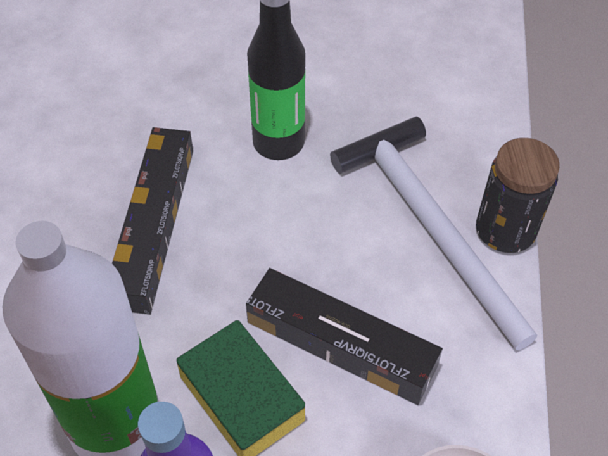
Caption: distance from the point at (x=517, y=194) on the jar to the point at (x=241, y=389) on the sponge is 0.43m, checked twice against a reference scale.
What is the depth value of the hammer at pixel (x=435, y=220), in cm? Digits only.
129.3
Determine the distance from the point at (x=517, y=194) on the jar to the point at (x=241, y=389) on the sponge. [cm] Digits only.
43
